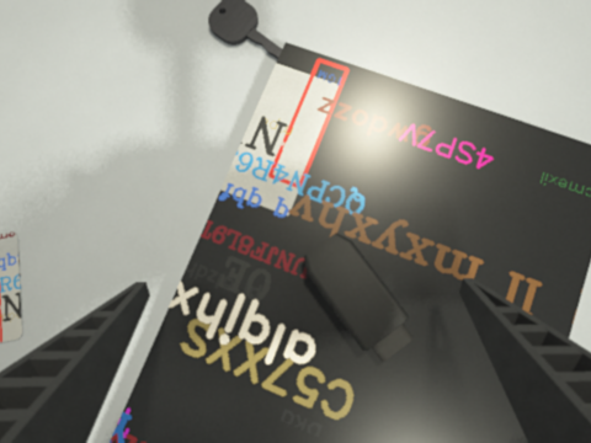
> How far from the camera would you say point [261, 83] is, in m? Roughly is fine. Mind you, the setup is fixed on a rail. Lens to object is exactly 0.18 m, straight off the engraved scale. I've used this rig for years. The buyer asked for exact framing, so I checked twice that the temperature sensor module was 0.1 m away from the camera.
0.18 m
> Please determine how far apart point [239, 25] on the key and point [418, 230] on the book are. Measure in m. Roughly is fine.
About 0.14 m
